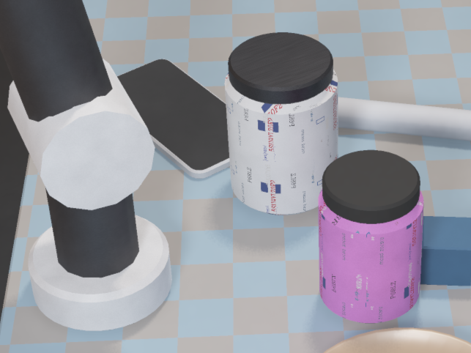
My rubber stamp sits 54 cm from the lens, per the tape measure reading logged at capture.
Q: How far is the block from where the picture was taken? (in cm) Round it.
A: about 105 cm
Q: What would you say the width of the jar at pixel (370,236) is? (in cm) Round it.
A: about 7 cm
